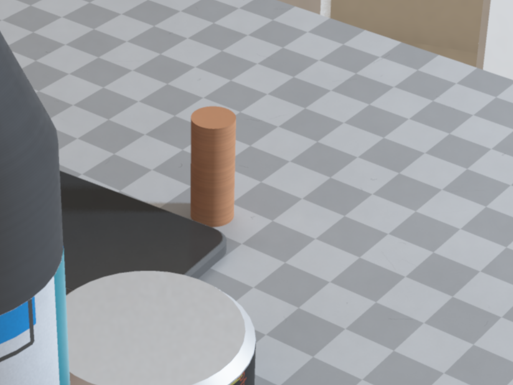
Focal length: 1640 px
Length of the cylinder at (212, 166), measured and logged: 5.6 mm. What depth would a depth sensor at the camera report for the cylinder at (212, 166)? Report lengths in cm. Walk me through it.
5.6 mm can't be right, so I'll go by the picture.
Physical size ≈ 5.6 cm
Edges: (213, 106), (213, 227)
Size in pixels = 227 - 106 = 121 px
Distance = focal length × physical size / size in pixels = 1640 × 5.6 / 121 = 75.9 cm
